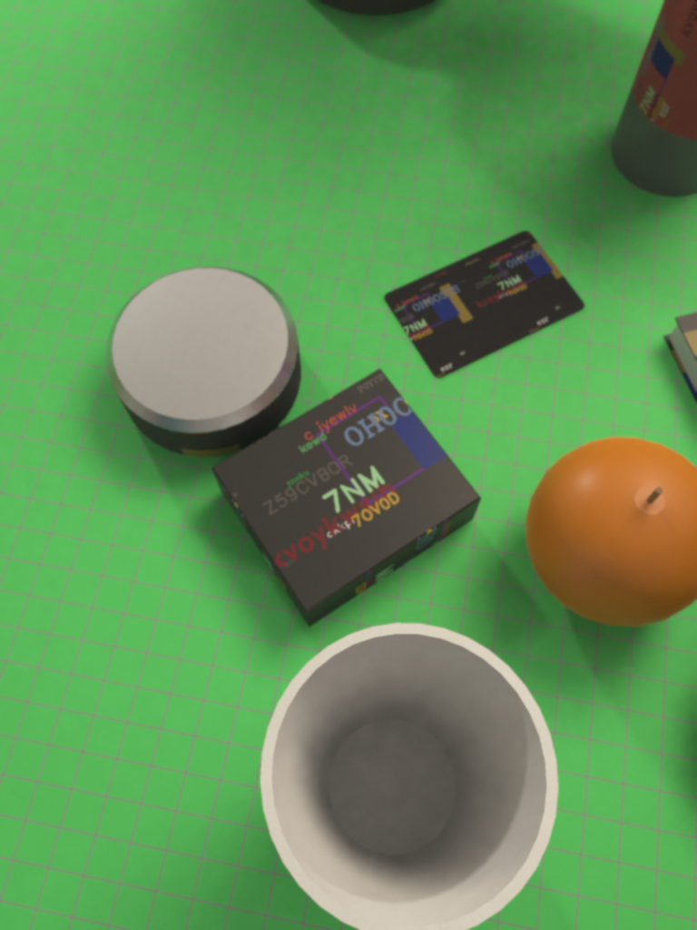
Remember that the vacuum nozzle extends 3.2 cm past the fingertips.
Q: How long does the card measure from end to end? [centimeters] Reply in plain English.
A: The true length of the card, not its pixel size, is 8.5 cm.
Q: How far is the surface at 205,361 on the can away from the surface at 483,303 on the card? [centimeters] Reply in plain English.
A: As the crow flies, the surface at 205,361 on the can to the surface at 483,303 on the card is 14.3 cm.
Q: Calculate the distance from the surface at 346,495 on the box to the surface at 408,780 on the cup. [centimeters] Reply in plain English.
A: The straight-line distance between the surface at 346,495 on the box and the surface at 408,780 on the cup is 11.4 cm.
